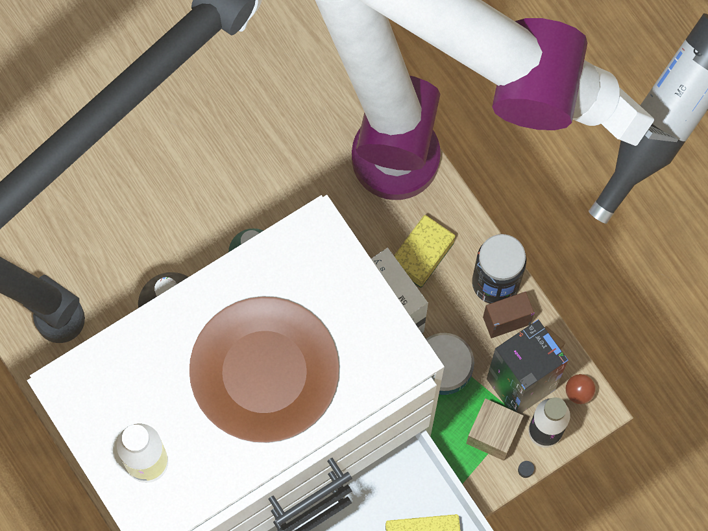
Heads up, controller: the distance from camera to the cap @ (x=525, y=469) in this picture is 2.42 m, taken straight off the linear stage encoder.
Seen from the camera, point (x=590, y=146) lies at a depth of 3.32 m.
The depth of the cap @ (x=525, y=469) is 2.42 m.
